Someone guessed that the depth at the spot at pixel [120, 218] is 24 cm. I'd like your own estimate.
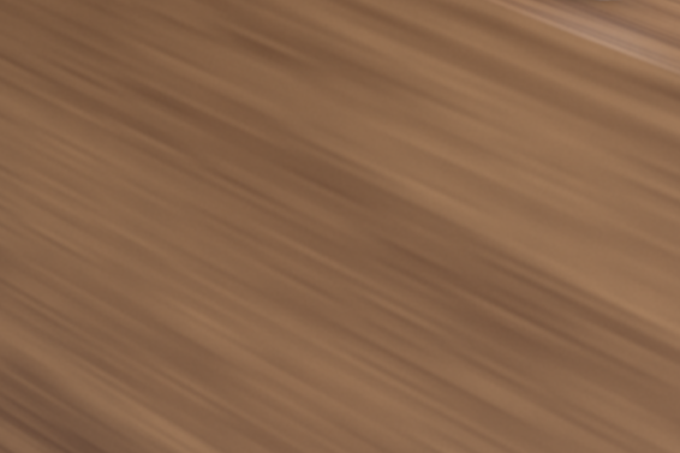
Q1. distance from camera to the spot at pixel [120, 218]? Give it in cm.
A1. 49.2

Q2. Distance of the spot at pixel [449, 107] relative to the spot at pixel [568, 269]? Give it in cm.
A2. 5.3

